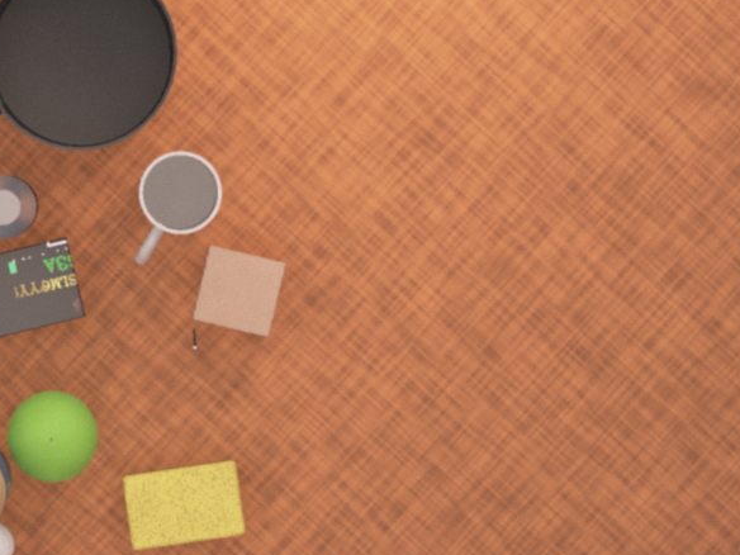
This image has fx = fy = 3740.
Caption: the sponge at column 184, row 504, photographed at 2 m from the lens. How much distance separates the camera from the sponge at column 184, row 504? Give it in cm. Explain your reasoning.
Depth = 200.0 cm (as stated)
There's nothing to calculate: the depth is 200.0 cm.
